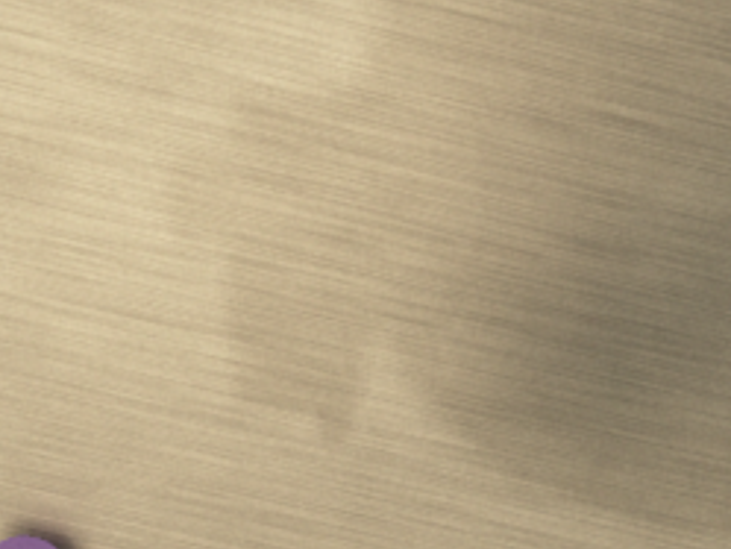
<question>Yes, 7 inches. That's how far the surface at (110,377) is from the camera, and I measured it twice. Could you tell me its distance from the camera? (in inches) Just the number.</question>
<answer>7</answer>
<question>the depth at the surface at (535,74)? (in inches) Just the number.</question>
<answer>6</answer>
